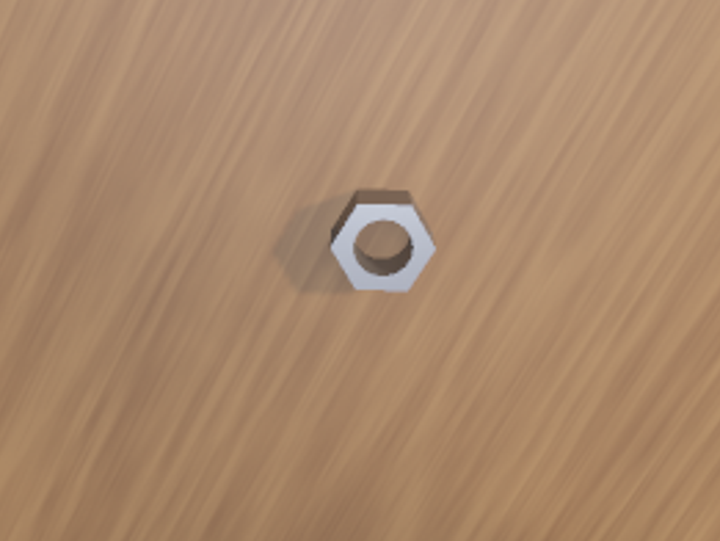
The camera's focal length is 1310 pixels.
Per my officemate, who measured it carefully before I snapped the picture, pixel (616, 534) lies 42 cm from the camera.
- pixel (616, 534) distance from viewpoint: 42 cm
